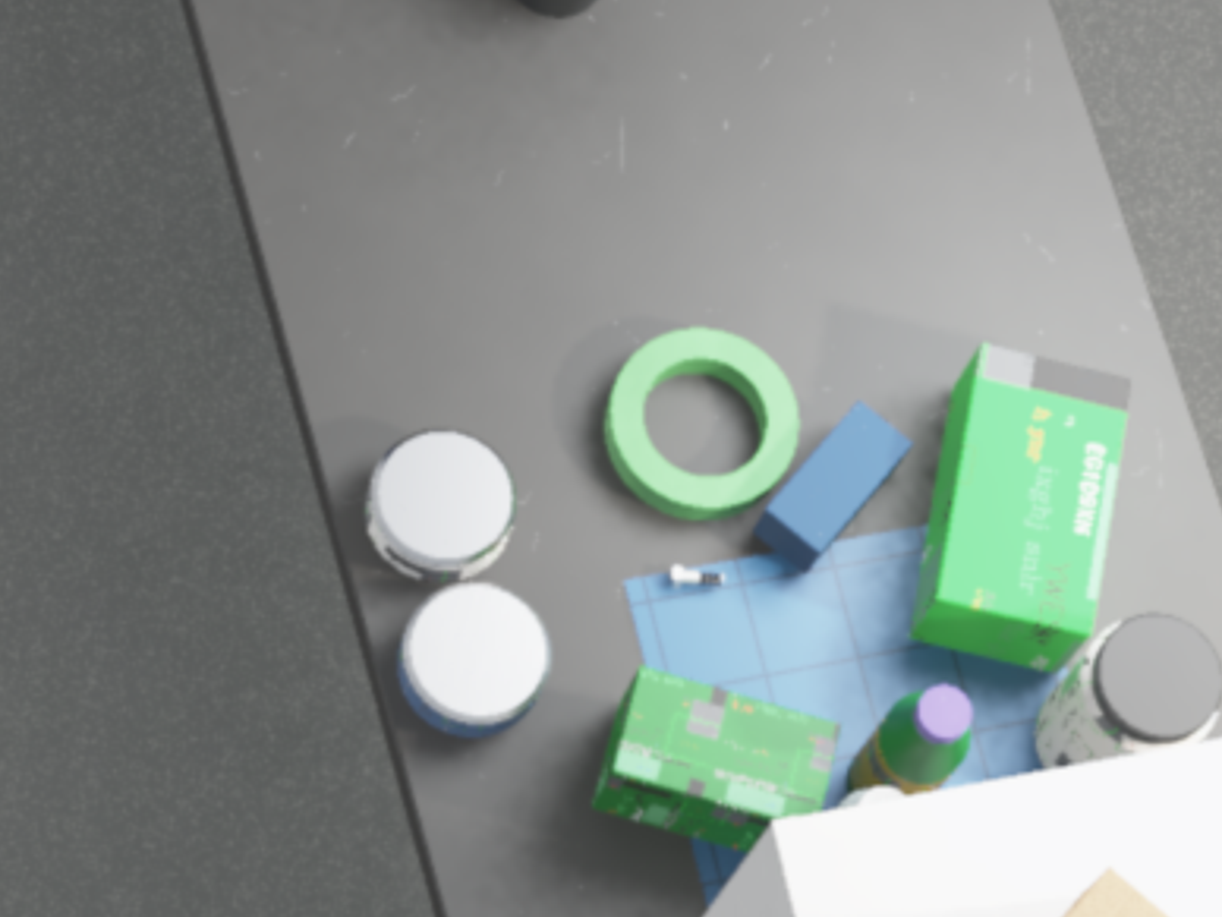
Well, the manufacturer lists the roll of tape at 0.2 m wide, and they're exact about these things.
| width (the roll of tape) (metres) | 0.2 |
